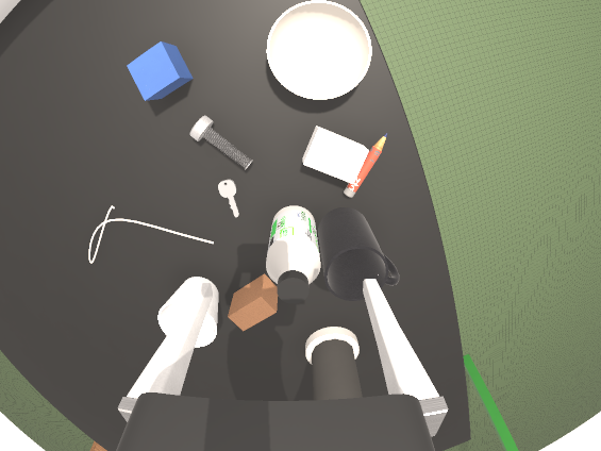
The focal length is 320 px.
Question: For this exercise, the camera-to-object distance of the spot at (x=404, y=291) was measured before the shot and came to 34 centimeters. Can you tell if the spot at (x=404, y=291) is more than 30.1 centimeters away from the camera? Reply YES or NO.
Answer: YES

